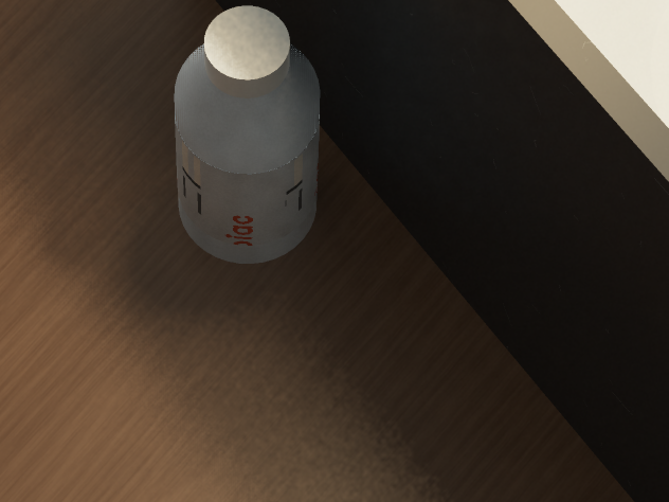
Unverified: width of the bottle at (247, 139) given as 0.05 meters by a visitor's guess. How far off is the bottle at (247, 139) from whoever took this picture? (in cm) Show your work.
Actual span ≈ 5.1 cm
Opposite edges: (176, 134), (318, 134)
Span in pixels = 318 - 176 = 142 px
Focal length ≈ 3730 px
Distance from the camera = focal length · actual span / span in pixels = 3730 · 5.1 / 142 = 134.0 cm
